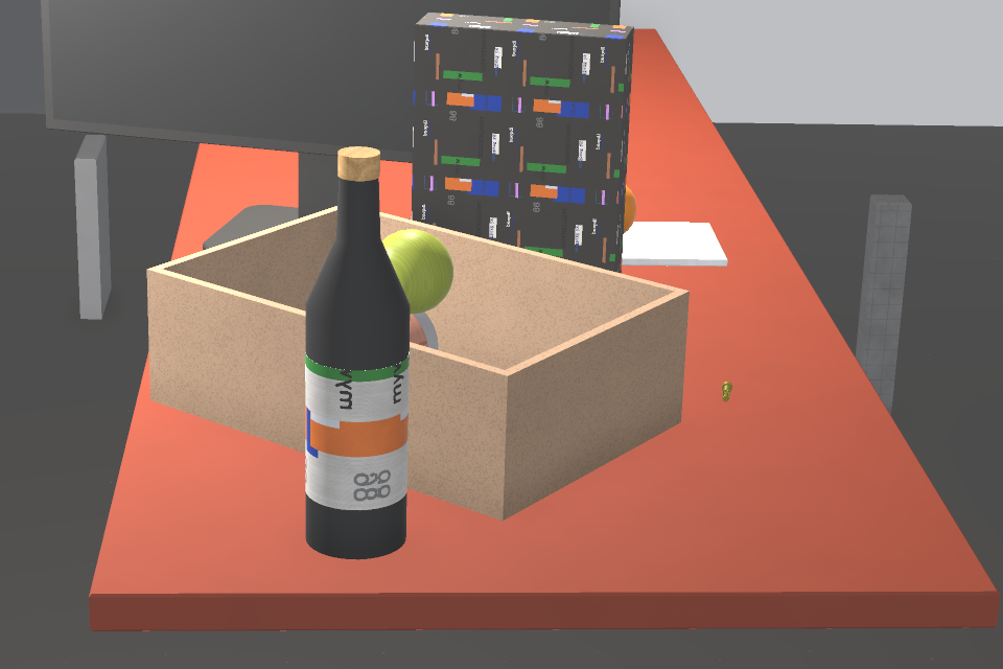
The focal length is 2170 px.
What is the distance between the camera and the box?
Approximately 1.96 m
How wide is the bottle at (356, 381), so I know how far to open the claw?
Approximately 0.07 m
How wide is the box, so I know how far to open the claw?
Approximately 0.2 m
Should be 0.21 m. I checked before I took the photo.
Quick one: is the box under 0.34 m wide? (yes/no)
Yes
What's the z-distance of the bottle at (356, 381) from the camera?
Approximately 1.67 m
